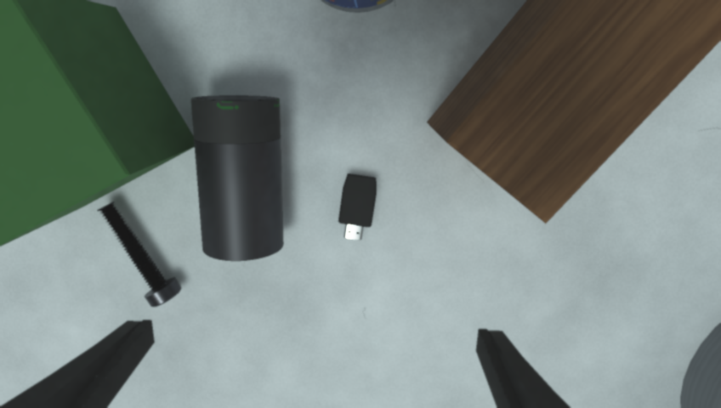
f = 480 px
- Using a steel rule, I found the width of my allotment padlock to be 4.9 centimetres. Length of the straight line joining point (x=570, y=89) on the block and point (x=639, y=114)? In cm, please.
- Approximately 2.2 centimetres.
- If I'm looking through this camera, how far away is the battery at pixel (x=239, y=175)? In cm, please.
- Approximately 17.6 centimetres.
